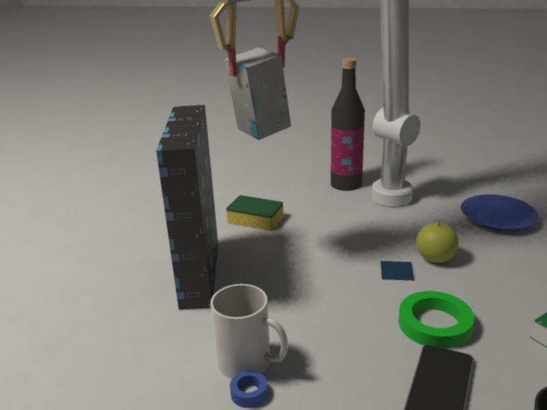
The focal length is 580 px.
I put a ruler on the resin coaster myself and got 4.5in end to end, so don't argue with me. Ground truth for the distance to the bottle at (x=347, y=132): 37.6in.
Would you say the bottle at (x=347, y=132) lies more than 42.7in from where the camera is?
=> no
